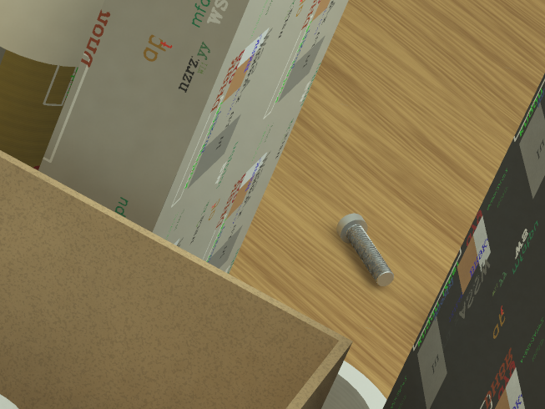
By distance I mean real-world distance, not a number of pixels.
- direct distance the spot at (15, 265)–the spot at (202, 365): 84 mm
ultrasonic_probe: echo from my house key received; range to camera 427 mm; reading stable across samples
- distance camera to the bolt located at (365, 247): 1491 mm
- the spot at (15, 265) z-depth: 1128 mm
